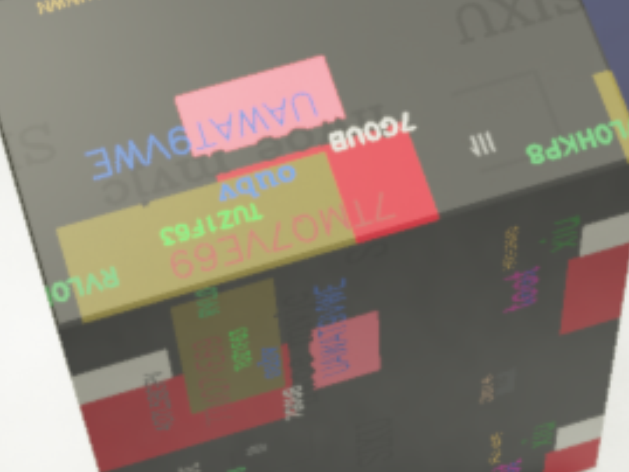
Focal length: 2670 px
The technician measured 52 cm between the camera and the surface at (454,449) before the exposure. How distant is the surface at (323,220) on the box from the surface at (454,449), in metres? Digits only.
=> 0.107
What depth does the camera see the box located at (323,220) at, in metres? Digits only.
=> 0.426
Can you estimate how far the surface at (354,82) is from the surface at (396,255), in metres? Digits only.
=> 0.029
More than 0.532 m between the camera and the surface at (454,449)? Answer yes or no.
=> no
